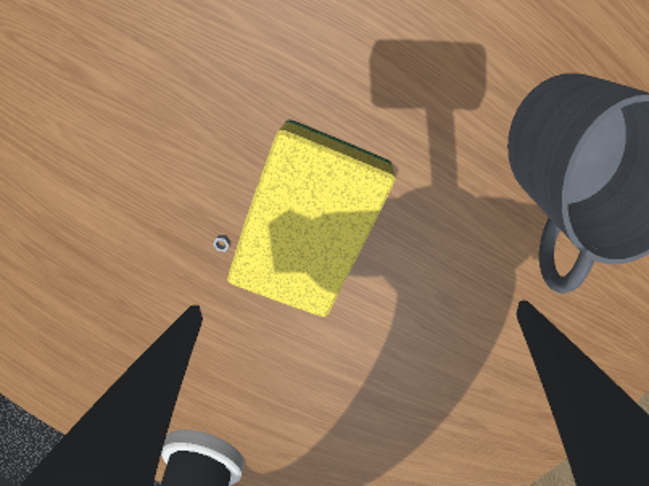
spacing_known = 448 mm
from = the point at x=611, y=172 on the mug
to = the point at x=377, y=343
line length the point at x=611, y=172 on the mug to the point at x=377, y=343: 448 mm
